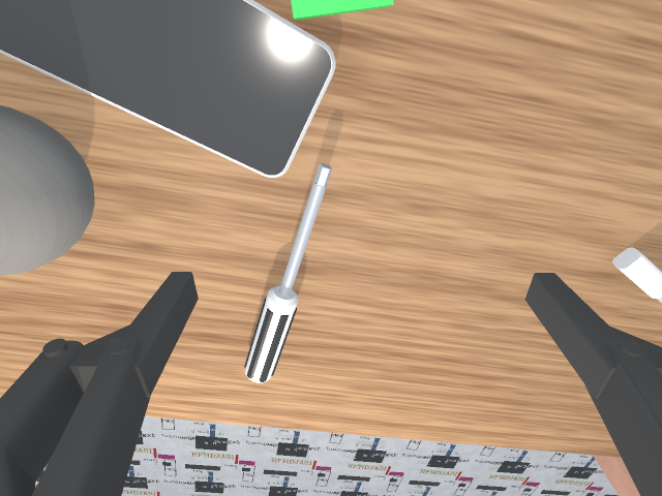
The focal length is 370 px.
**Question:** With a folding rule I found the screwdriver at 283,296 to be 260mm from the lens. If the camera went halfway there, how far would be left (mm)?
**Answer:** Going by the figure you gave, it's 130mm.

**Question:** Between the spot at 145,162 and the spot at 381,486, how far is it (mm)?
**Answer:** Straight-line distance, the spot at 381,486 to the spot at 145,162: 2575mm.

